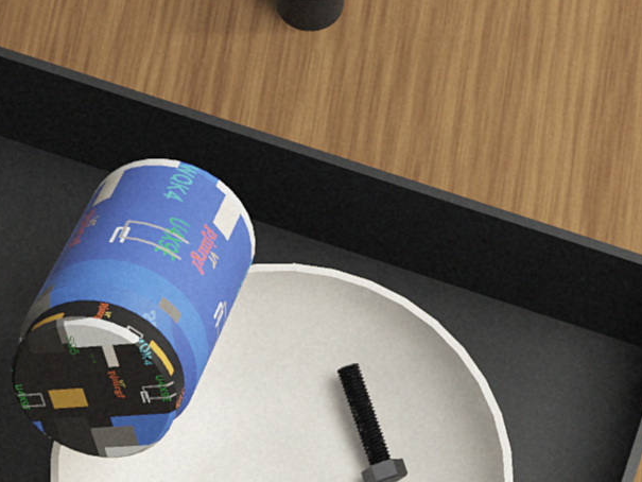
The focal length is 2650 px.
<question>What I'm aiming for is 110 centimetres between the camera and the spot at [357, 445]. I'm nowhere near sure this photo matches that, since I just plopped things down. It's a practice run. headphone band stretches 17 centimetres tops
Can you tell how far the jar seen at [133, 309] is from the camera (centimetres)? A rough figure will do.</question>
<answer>The distance from the camera to the jar seen at [133, 309] is 95 centimetres.</answer>
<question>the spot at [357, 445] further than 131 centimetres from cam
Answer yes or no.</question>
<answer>No</answer>
